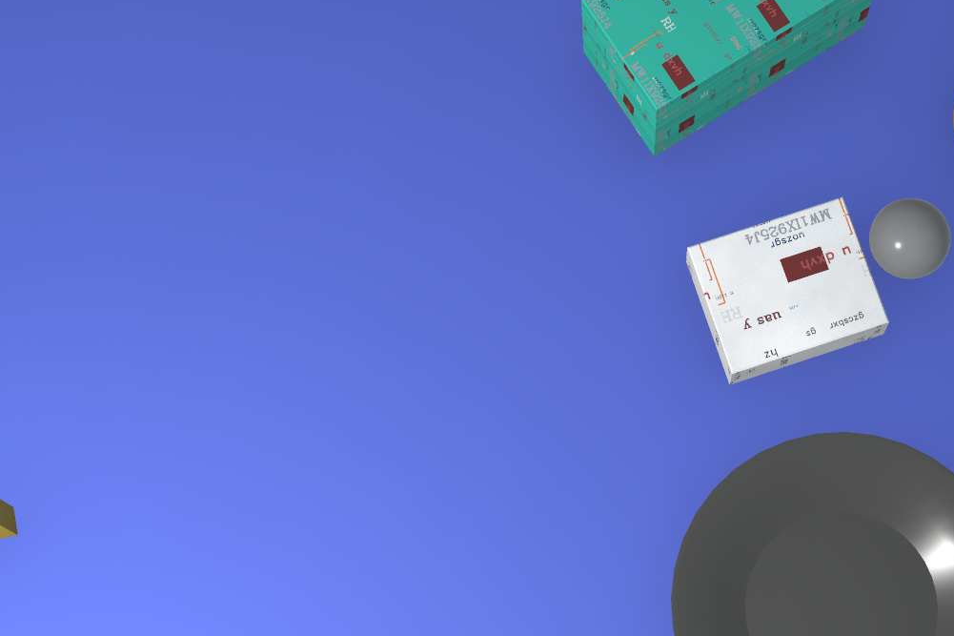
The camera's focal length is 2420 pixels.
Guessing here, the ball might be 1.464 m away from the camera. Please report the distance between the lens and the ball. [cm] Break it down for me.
Real size ≈ 3.9 cm
Endpoints: (869, 238), (950, 238)
Size in the image = 950 - 869 = 81 px
Depth = focal length × real size / size in the image = 2420 × 3.9 / 81 = 116.5 cm
